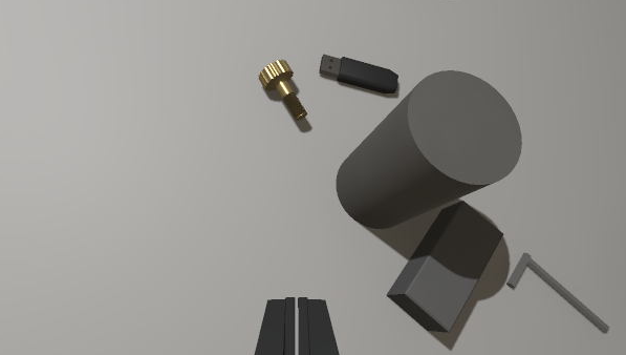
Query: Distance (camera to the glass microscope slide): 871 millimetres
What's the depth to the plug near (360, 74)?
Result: 250 millimetres
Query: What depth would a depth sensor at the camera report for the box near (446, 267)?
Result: 210 millimetres
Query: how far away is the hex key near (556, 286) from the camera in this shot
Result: 245 millimetres
